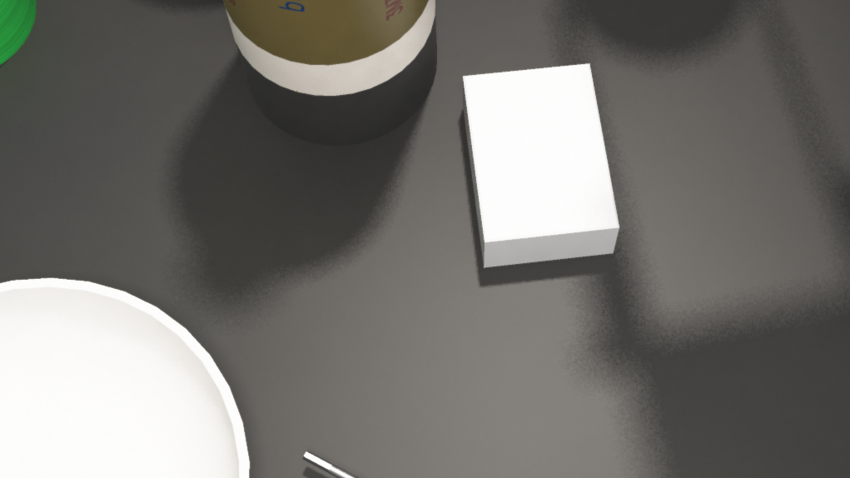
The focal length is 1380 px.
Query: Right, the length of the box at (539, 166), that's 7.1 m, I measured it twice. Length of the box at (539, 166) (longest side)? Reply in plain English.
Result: It looks closer to 7.1 cm, so I'd double-check that 7.1 m.
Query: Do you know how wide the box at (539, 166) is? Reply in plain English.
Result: The box at (539, 166): about 4.9 cm.
